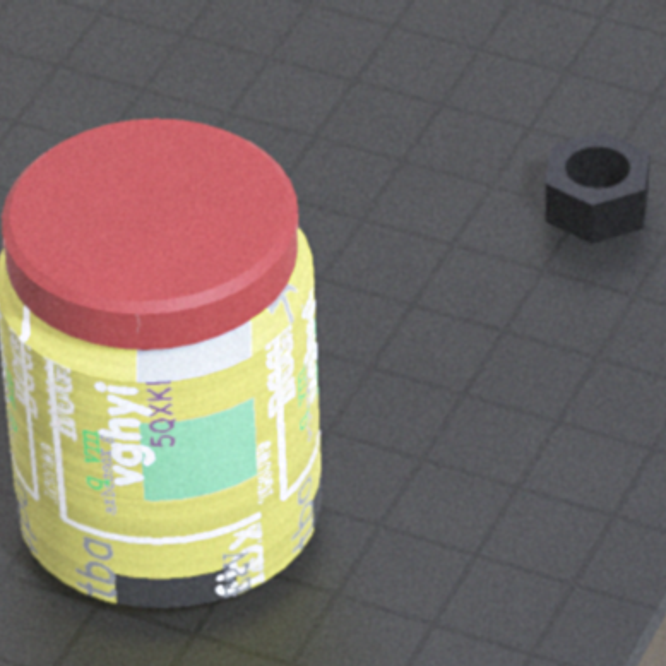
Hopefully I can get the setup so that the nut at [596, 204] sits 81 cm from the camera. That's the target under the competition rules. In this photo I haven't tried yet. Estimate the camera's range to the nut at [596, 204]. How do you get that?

Real span ≈ 2.6 cm
Edges: (545, 186), (647, 190)
Apparent span = √((647 − 545)² + (190 − 186)²) = 102 px
Focal length ≈ 4790 px
Depth = focal length × real span / apparent span = 4790 × 2.6 / 102 = 122.1 cm
